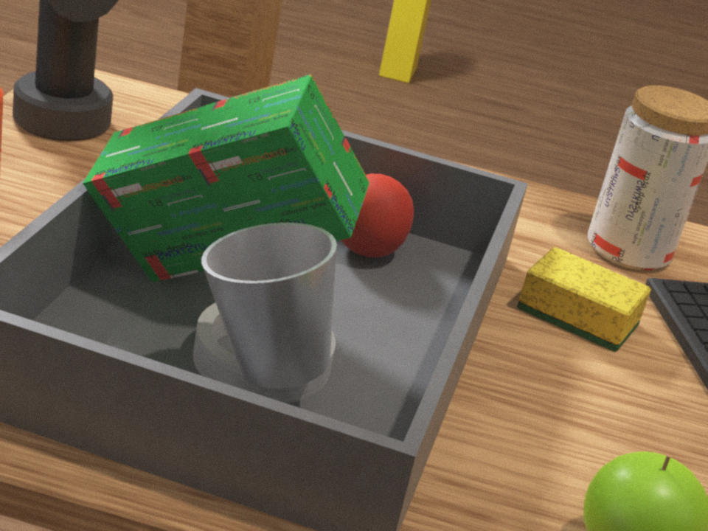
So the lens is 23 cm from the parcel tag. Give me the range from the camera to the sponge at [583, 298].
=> Approximately 96.3 cm
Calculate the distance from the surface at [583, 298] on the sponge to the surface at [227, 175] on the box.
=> Approximately 30.5 cm
